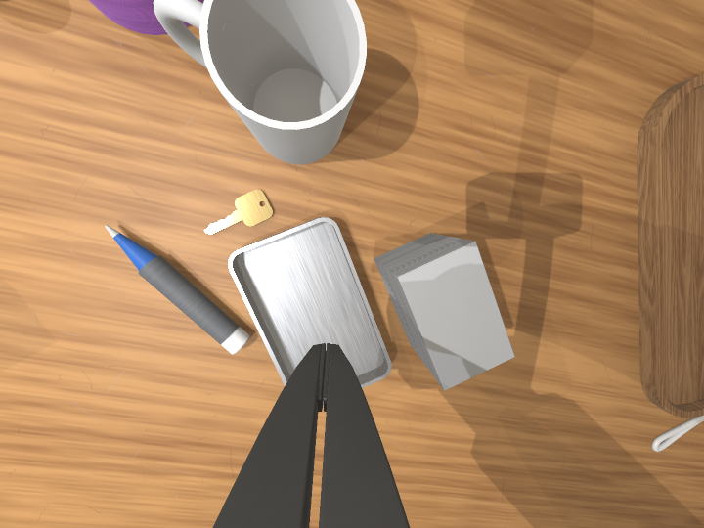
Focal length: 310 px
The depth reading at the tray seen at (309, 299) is 0.245 meters.
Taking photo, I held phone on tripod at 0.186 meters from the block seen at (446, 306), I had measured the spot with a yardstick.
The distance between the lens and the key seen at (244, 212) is 0.228 meters.
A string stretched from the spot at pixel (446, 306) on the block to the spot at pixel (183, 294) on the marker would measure 0.18 meters.
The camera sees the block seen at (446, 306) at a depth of 0.186 meters.
